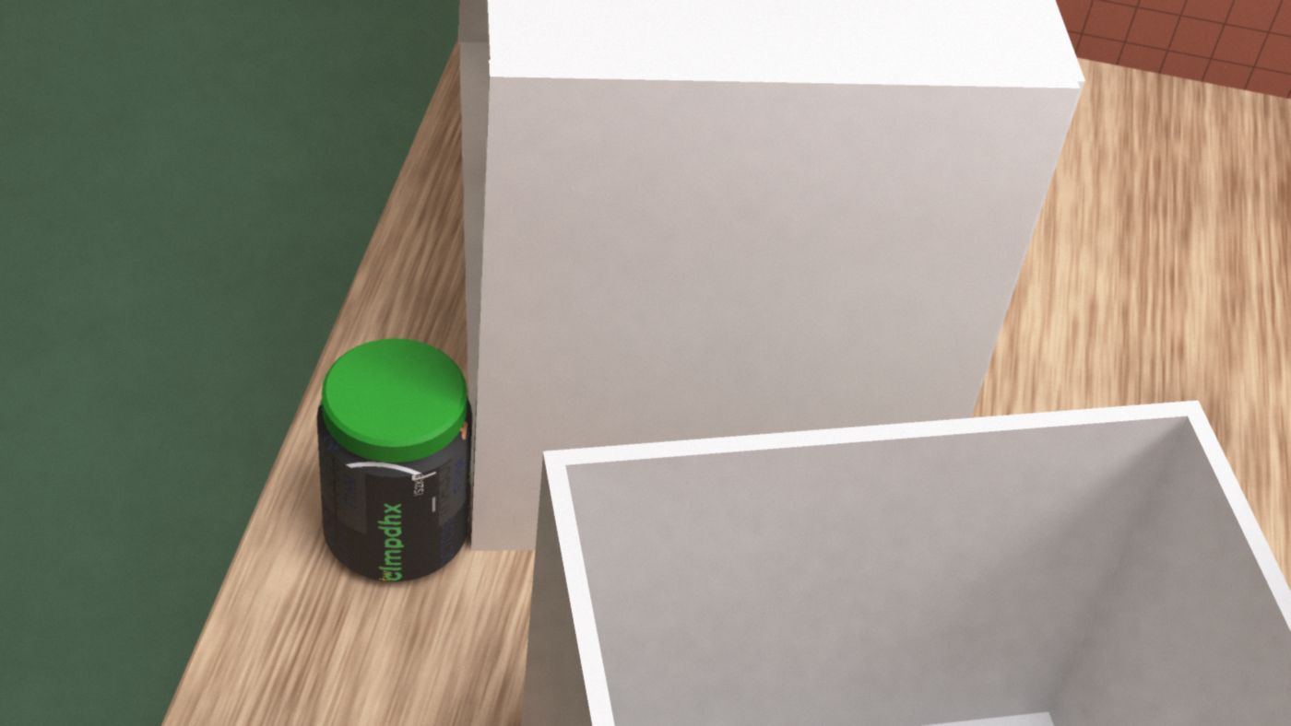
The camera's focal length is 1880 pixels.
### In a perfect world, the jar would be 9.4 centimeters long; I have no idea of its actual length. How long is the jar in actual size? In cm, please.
11.9

